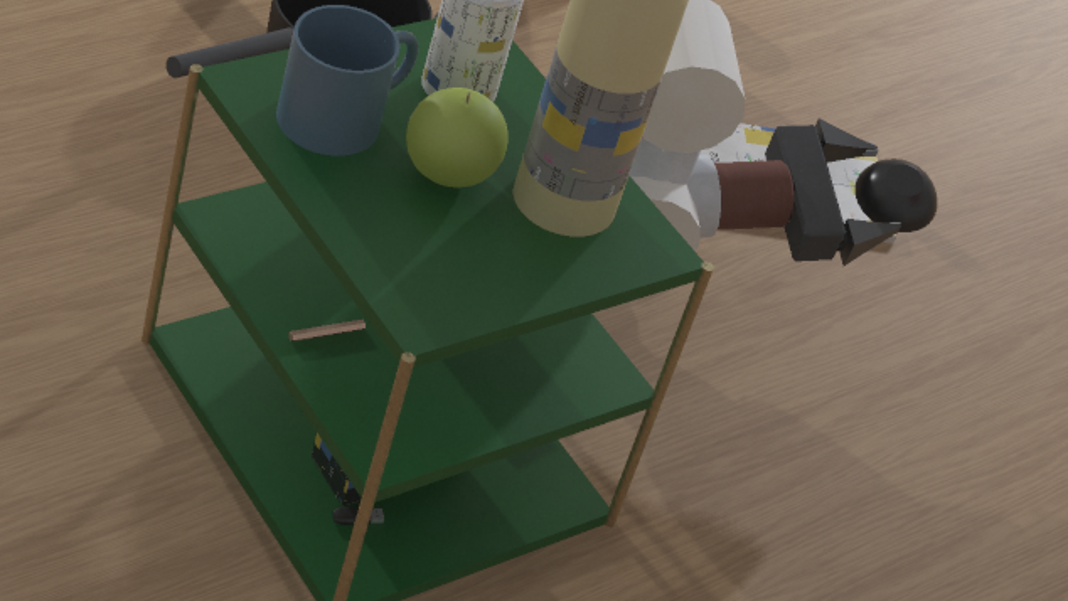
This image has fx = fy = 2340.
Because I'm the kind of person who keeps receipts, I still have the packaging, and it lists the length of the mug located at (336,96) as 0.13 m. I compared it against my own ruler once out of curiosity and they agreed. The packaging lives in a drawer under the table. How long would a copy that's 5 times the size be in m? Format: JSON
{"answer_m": 0.65}
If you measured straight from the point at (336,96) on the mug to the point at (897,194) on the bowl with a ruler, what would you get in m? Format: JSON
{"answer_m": 0.72}
